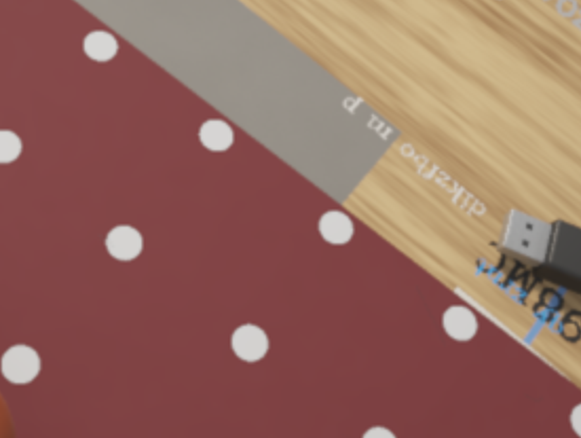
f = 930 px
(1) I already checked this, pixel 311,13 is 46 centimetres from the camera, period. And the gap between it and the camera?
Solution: 46 centimetres.
